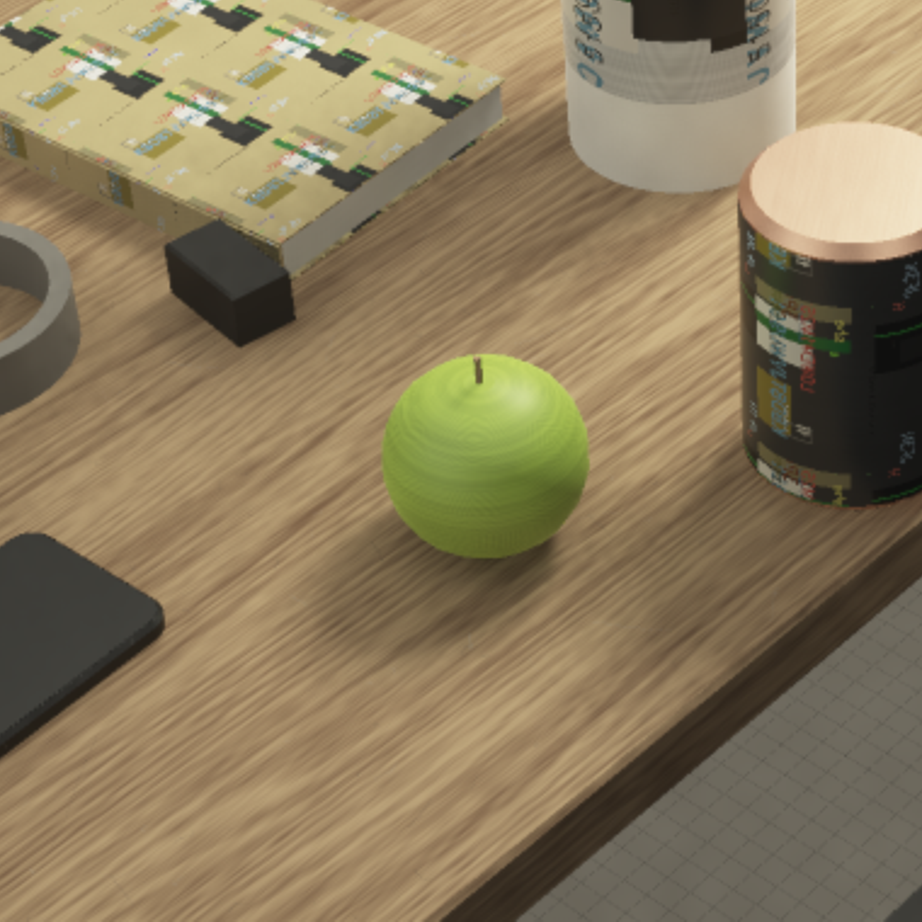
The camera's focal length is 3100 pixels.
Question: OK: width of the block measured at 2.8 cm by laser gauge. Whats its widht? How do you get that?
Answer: Real size: about 2.8 cm (as stated)
Answer: 2.8 cm
